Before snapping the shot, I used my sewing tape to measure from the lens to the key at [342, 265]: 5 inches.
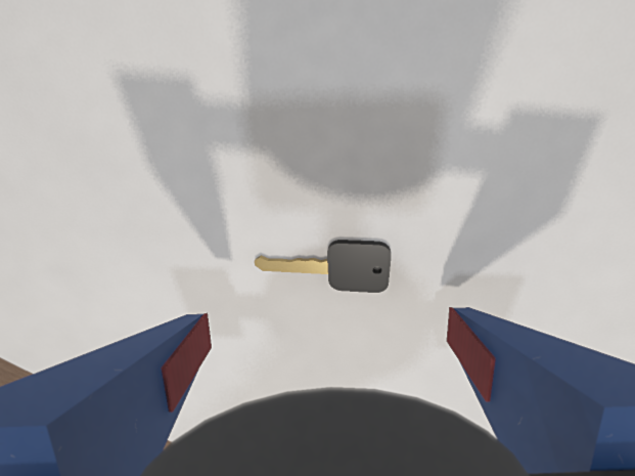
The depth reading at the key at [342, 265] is 5 inches.
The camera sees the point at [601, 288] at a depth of 4.6 inches.
